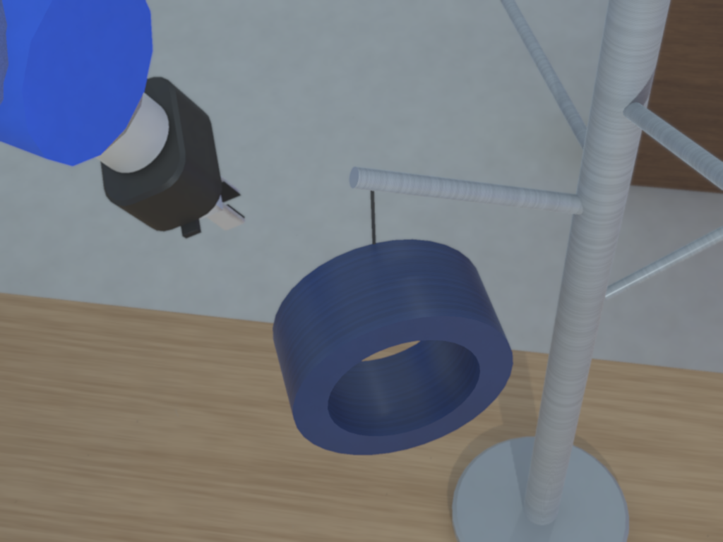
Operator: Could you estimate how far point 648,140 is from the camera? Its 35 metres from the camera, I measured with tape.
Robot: That 35 metres doesn't fit this picture. I'd estimate 2.15 metres.
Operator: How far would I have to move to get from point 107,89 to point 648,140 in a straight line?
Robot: About 1.728 metres
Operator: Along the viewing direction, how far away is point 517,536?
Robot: About 0.759 metres
